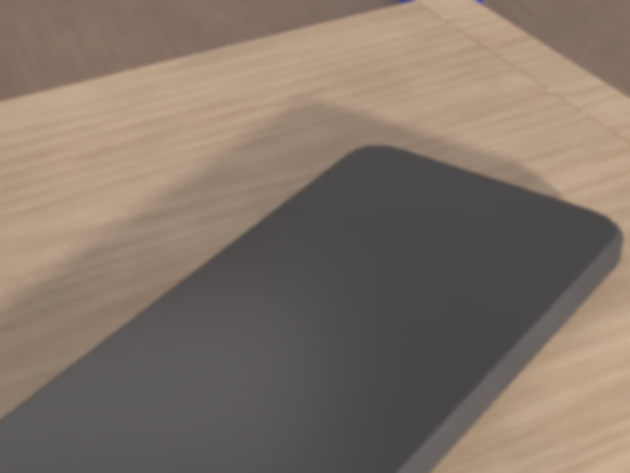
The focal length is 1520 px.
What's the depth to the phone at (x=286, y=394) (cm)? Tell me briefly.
Depth: 28.7 centimetres.
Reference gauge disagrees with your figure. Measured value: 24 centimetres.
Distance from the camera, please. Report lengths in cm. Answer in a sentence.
The camera is 24 centimetres from the phone at (x=286, y=394).
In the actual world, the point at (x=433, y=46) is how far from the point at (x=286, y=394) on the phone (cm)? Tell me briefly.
Straight line: 14.4 centimetres.
